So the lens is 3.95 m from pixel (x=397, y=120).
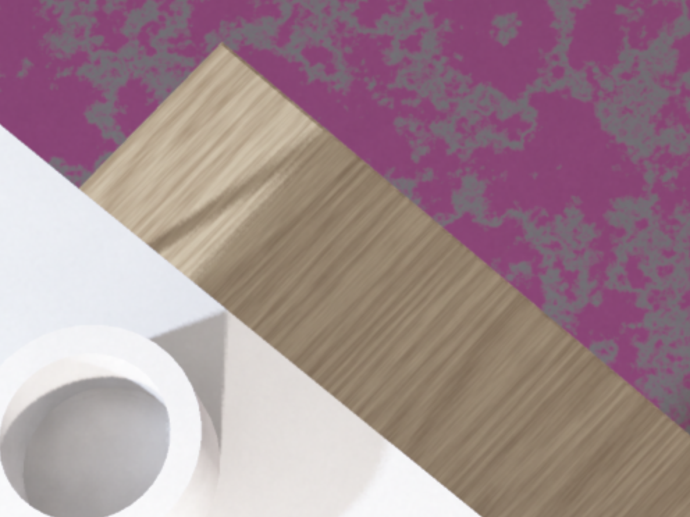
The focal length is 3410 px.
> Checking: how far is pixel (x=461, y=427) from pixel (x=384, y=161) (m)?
It comes to 1.46 m.
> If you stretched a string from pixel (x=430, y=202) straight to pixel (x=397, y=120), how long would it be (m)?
I get 0.11 m.
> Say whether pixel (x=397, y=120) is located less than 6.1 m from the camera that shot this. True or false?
True.
